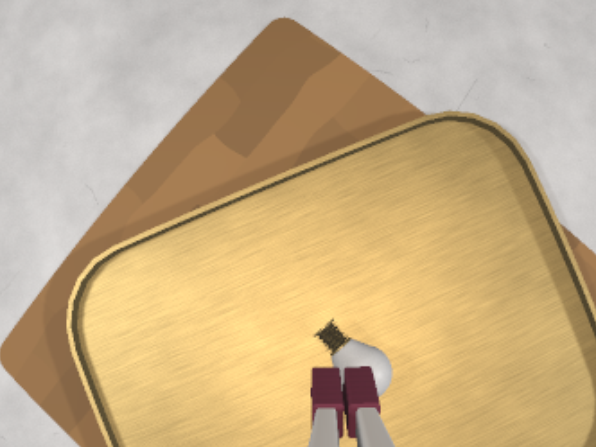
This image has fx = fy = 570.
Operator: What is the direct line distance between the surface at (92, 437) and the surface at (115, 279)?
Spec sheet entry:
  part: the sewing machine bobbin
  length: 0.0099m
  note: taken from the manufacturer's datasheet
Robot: 0.093m
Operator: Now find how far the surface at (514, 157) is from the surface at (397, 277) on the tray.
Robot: 0.097m
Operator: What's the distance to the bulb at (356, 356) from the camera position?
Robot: 0.271m
